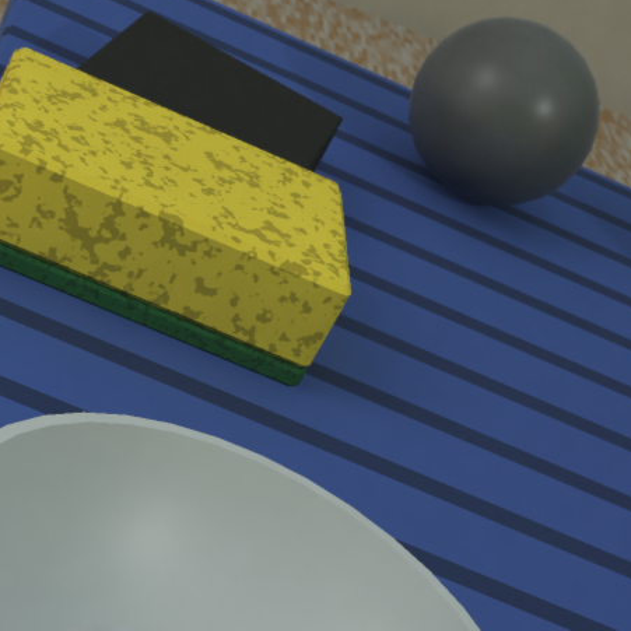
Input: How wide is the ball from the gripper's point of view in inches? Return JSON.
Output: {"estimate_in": 2.6}
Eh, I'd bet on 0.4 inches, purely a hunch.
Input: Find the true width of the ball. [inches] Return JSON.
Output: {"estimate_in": 2.6}
